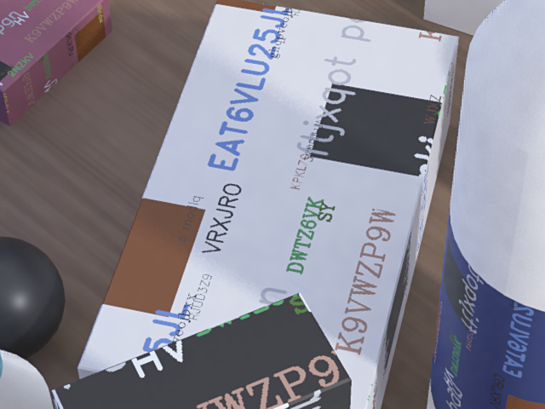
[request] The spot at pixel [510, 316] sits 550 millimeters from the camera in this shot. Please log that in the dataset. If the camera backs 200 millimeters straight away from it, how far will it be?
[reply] It works out to 750 millimeters.
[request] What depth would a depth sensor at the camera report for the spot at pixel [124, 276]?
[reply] That's 654 millimeters.
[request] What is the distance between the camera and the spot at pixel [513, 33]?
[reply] That's 488 millimeters.
